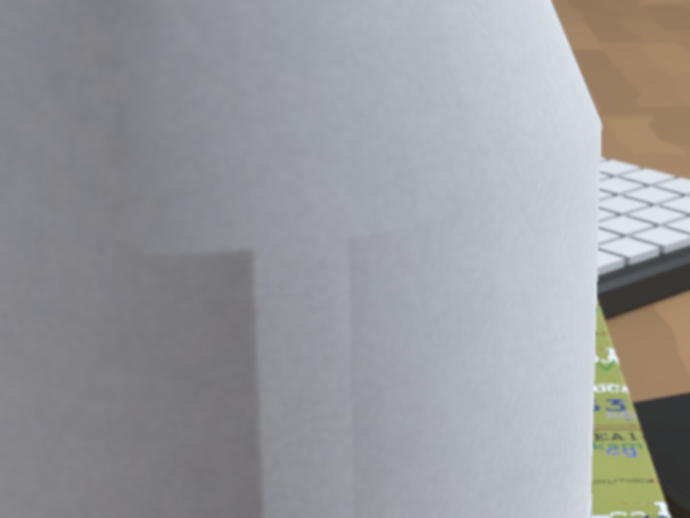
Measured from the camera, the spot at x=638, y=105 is 94.3 centimeters away.
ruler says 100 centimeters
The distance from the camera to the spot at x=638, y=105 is 100 centimeters.
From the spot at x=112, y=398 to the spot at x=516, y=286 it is 3.5 centimeters.
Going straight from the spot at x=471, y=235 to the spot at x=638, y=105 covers 87 centimeters.
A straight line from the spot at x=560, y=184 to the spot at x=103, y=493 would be 4.6 centimeters long.
